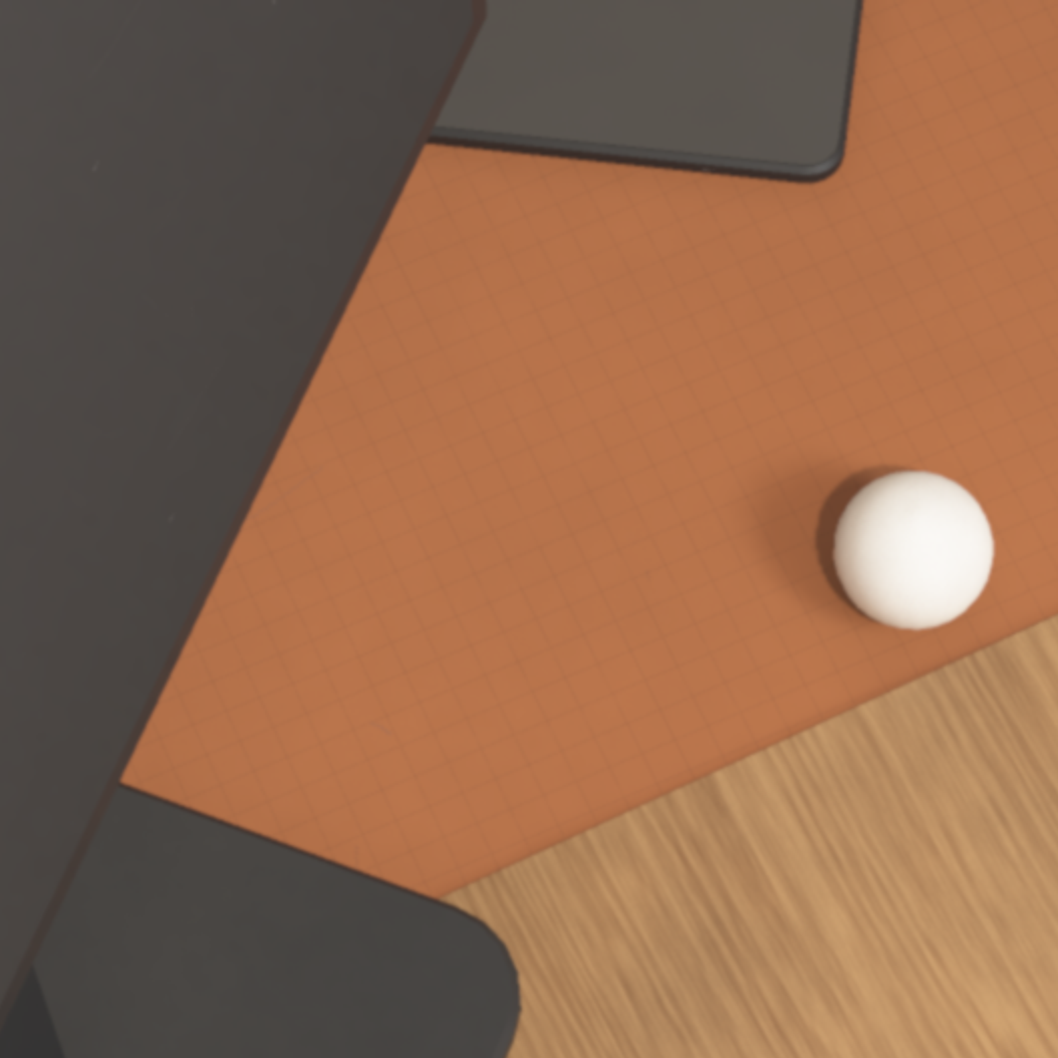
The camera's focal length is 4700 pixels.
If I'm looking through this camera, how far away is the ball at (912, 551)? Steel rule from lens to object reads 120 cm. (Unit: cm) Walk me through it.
Distance from the camera ≈ 120.0 cm (from the question)
Answer: 120.0 cm
